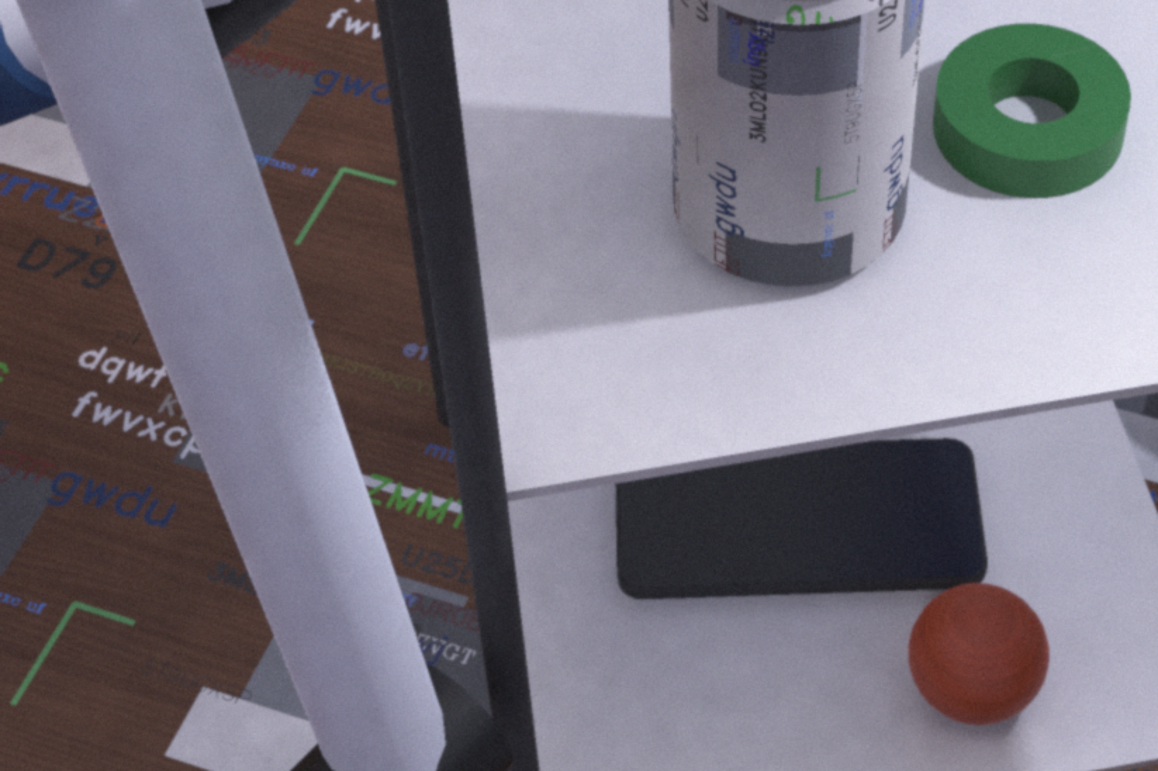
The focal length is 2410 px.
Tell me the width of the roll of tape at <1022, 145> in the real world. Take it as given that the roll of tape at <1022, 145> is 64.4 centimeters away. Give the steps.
Distance from the camera = 64.4 cm (given)
Edges: (934, 98), (1125, 122)
Apparent size = √((1125 - 934)² + (122 - 98)²) = 193 px
True size = distance from the camera × apparent size / focal length = 64.4 × 193 / 2410 = 5.2 cm
